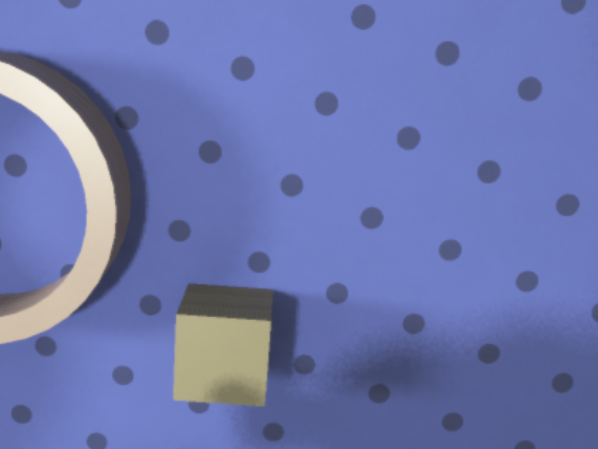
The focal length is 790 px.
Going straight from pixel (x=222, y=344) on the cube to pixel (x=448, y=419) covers 3.8 inches.
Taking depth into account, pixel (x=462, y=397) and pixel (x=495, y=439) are 0.9 inches apart.
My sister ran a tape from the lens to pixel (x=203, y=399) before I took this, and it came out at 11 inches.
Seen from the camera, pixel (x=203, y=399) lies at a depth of 11 inches.
